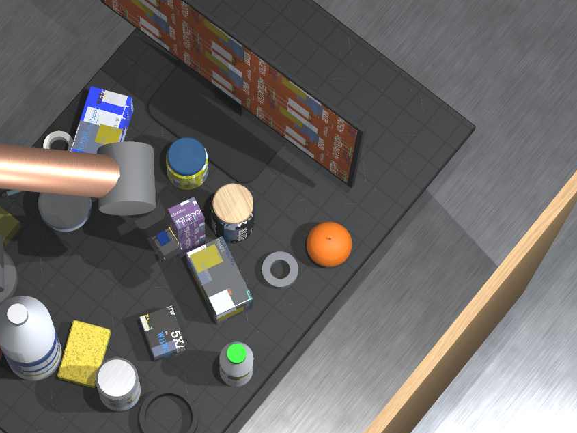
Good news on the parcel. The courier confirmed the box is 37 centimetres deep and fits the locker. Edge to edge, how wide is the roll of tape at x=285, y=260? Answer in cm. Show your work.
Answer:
Distance from the camera ≈ 369.2 cm
Edge pixels: (262, 270), (298, 270)
Size in pixels = 298 - 262 = 36 px
Focal length ≈ 2300 px
Physical size = distance from the camera · size in pixels / focal length = 369.2 · 36 / 2300 = 5.8 cm
